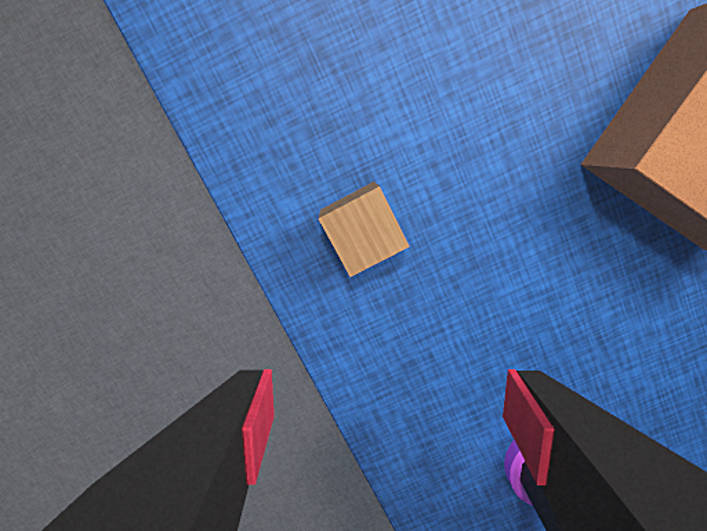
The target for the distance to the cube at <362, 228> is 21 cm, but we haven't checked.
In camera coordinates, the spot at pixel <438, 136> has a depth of 40 cm.
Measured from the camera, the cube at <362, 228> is 37 cm away.
